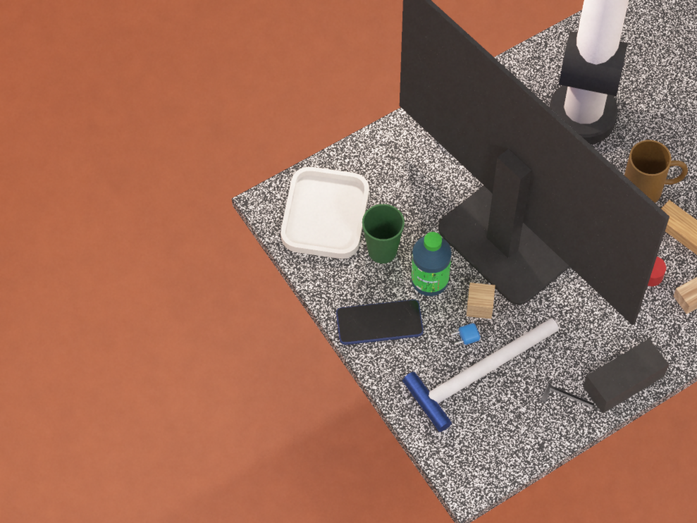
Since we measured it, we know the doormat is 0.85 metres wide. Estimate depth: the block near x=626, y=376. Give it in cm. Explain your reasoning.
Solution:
Actual size ~ 13.9 cm
Edges: (591, 397), (660, 354)
Apparent size = sqrt((660 - 591)**2 + (397 - 354)**2) = 81 px
Focal length ~ 1730 px
Depth = focal length * actual size / apparent size = 1730 * 13.9 / 81 = 296.9 cm
